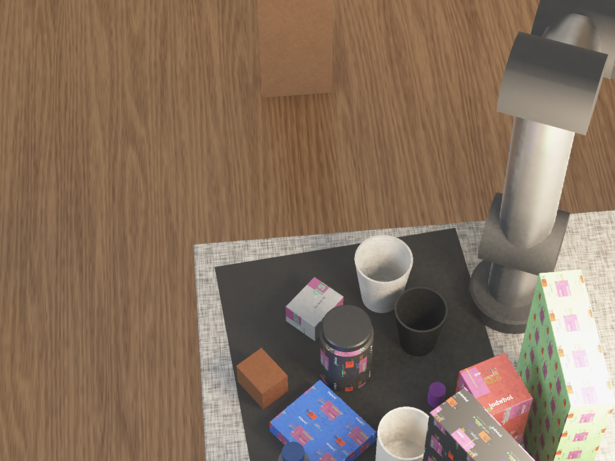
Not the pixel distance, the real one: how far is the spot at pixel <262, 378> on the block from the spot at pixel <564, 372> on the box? ~0.5m
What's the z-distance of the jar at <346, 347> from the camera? ~1.9m
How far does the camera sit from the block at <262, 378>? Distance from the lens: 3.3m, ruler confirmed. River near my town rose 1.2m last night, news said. 3.3m
